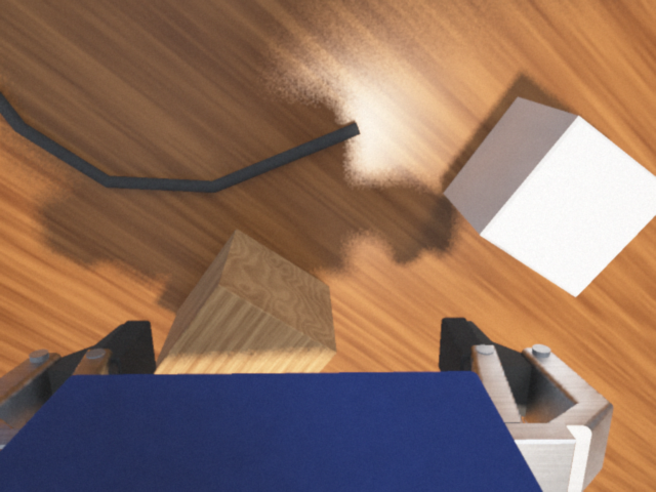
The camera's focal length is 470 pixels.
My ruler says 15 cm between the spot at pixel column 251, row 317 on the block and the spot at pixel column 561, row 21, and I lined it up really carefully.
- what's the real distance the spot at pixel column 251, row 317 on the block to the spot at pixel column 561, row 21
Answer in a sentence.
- The answer is 15 cm.
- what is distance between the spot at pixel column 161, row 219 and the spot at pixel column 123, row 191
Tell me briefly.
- 1.8 cm
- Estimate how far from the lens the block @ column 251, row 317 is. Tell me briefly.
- 15.7 cm.
